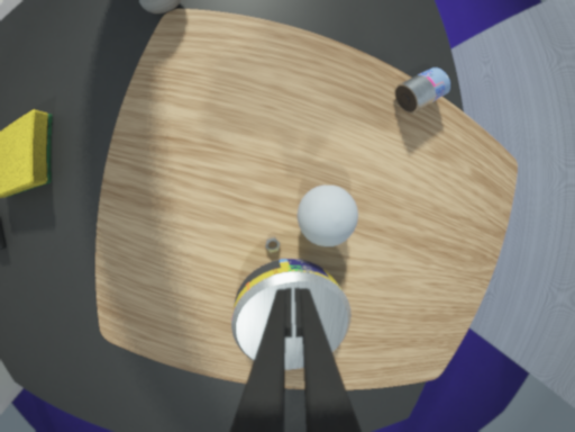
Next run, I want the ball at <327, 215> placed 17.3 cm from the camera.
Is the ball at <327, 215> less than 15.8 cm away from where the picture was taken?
yes
